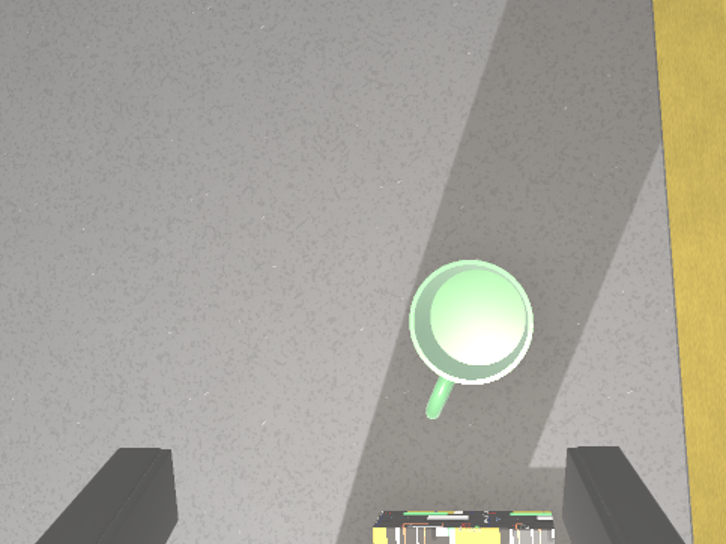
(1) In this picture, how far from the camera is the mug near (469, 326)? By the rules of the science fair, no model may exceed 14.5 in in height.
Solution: about 18.2 in
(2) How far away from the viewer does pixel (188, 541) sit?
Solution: about 20.4 in
